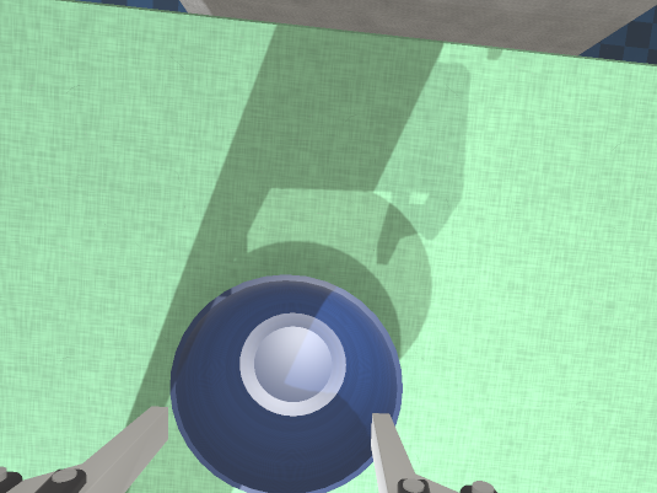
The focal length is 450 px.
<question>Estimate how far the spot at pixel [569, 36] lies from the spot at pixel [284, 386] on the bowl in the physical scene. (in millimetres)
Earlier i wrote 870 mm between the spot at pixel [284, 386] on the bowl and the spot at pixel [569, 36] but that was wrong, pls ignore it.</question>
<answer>Straight-line distance, the spot at pixel [284, 386] on the bowl to the spot at pixel [569, 36]: 992 mm.</answer>
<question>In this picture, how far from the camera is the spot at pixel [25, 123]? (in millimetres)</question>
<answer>The spot at pixel [25, 123] has a depth from the camera of 270 mm.</answer>
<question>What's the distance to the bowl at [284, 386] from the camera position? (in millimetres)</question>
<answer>The bowl at [284, 386] sits 276 mm from the camera.</answer>
